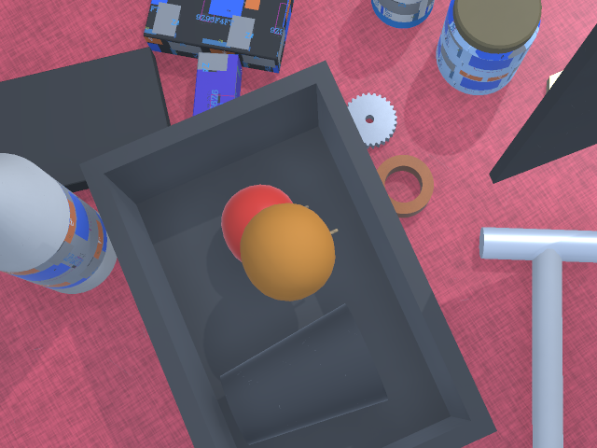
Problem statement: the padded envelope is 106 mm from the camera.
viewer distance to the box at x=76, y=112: 806 mm
